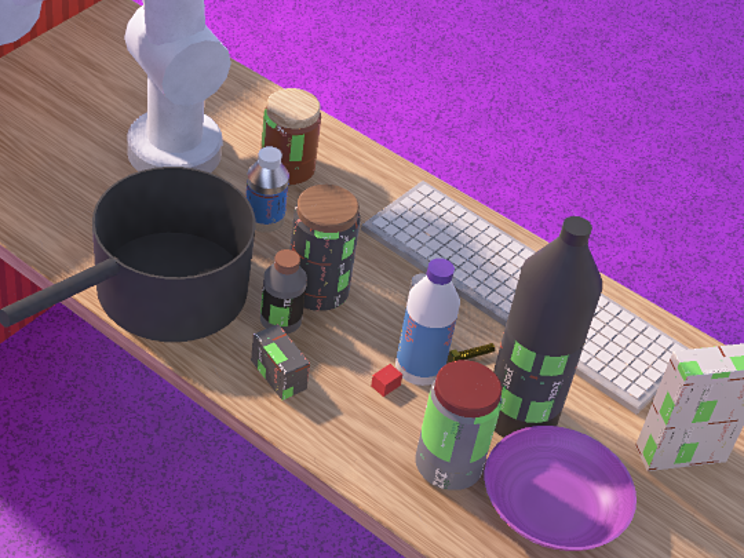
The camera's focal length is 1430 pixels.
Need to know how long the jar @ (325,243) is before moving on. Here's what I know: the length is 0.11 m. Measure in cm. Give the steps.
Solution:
True size = 11.0 cm, as given
There's nothing to calculate: the length is 11.0 cm.
